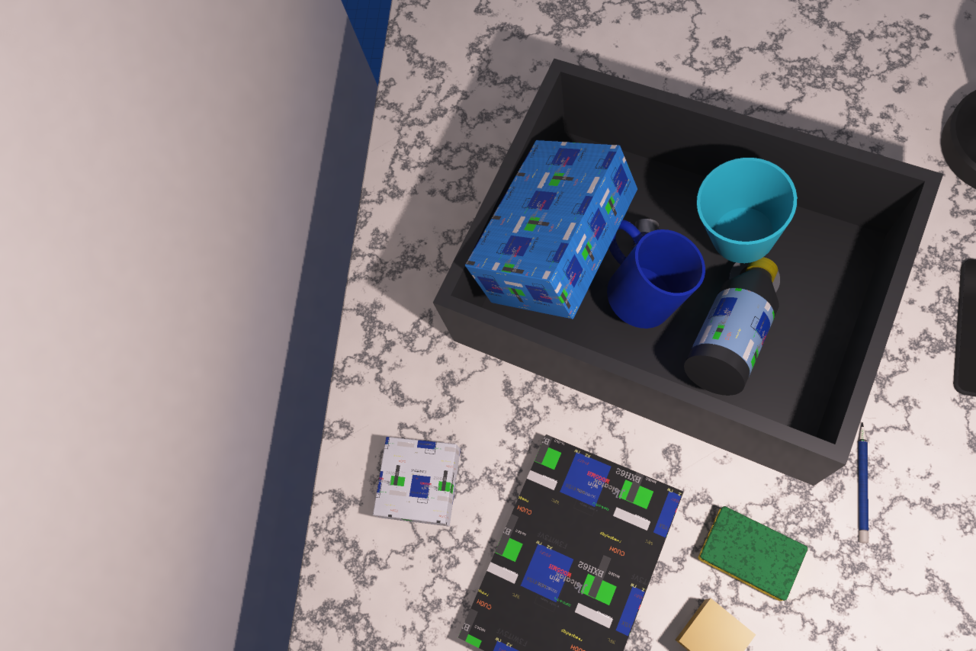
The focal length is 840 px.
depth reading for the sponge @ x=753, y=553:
79cm.
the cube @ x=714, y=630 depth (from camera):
75.2cm.
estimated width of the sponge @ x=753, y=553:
5.6cm.
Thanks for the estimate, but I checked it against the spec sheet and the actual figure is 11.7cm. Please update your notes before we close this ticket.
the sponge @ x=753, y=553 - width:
11.7cm.
